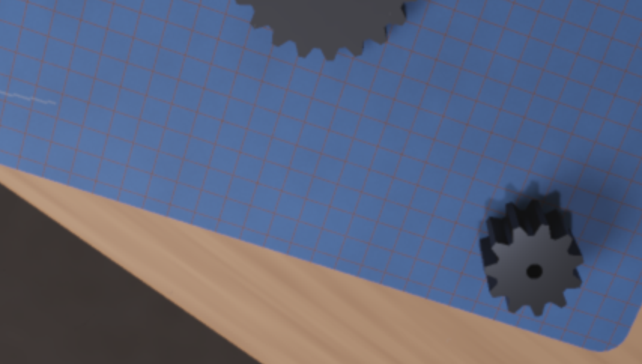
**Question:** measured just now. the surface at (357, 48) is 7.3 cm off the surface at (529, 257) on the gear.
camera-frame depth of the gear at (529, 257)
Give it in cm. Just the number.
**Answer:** 24.3

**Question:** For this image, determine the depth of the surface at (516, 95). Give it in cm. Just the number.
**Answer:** 24.9

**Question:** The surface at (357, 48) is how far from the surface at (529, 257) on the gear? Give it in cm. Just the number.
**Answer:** 7.3

